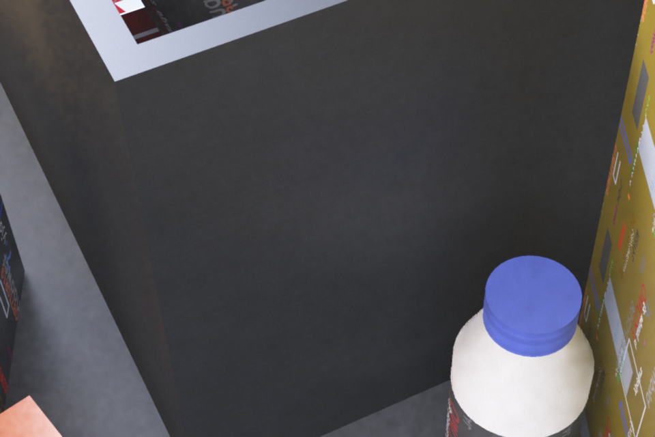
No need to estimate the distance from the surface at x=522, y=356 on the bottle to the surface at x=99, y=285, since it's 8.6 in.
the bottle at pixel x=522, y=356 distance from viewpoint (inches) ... 17.7
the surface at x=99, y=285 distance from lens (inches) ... 23.5
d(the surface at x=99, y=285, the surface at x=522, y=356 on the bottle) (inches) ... 8.6
